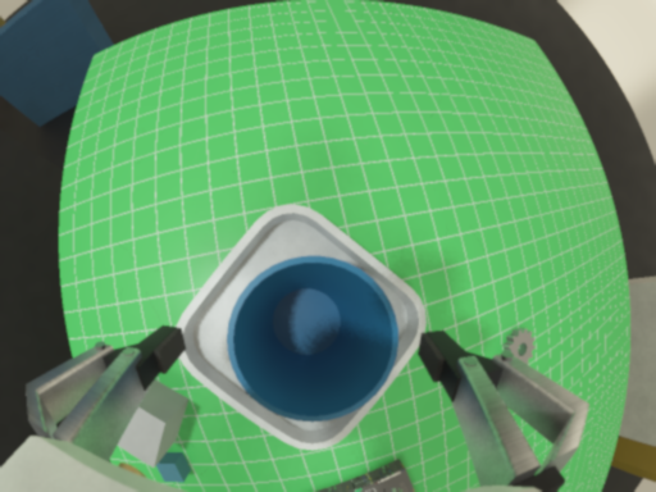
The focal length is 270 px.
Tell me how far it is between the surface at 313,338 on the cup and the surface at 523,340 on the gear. Approx. 7.9 in.
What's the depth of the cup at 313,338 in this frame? Approx. 7.5 in.
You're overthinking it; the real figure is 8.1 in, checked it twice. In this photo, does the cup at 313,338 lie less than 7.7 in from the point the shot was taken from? No.
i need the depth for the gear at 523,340 Approx. 8.8 in.
